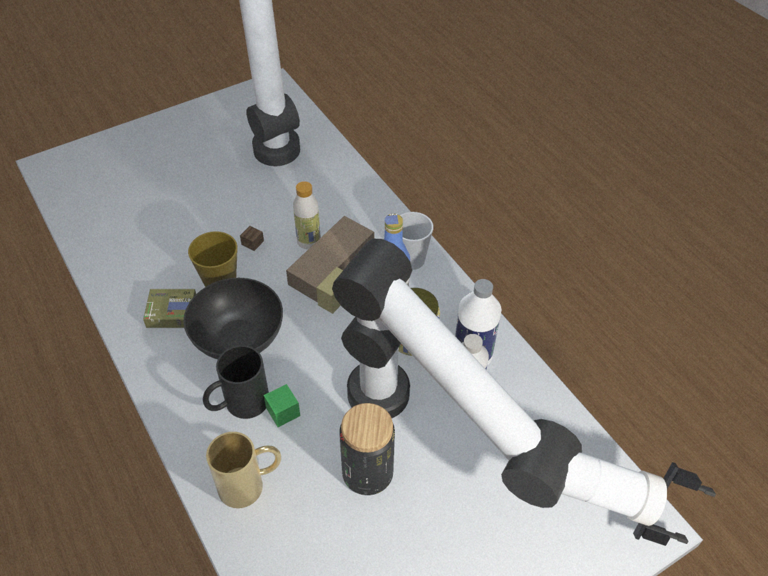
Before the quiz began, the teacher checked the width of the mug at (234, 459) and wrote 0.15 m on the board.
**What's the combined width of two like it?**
0.3 m

